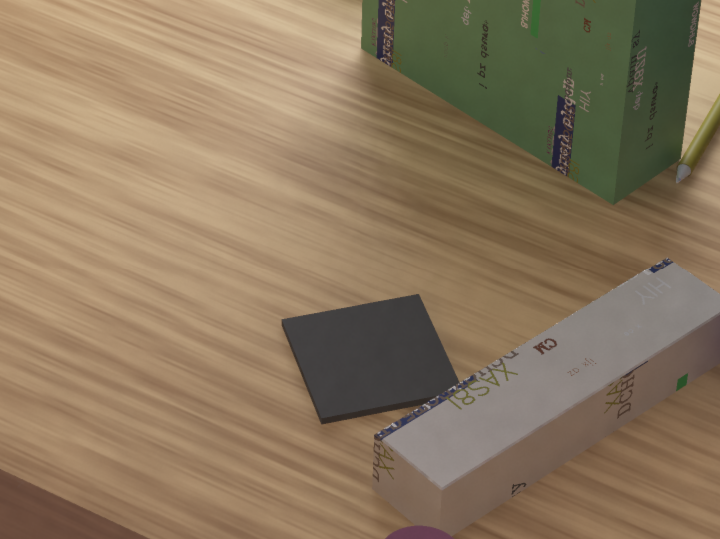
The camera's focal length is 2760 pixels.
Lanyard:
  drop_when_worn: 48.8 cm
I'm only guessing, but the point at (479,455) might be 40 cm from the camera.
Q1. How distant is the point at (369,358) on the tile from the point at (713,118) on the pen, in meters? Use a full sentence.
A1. A straight line from the point at (713,118) on the pen to the point at (369,358) on the tile would be 0.26 metres long.

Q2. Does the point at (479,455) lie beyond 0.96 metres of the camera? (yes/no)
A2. yes

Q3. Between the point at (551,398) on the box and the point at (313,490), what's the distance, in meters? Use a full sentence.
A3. In the real scene, the point at (551,398) on the box and the point at (313,490) are separated by 0.12 metres, point to point.

